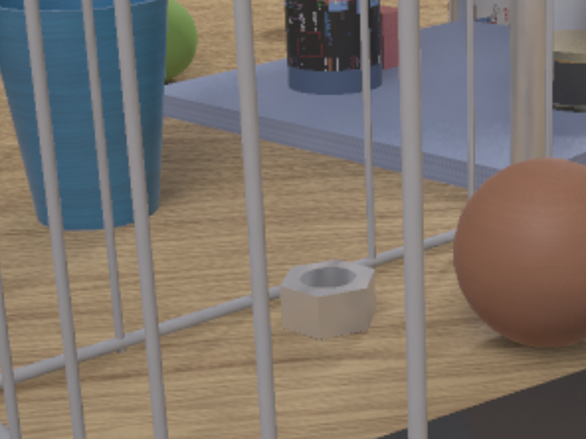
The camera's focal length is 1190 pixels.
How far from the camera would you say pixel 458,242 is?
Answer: approximately 40.9 cm
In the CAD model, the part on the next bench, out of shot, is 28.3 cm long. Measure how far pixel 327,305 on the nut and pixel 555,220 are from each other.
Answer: approximately 9.4 cm
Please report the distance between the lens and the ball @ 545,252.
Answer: approximately 38.2 cm
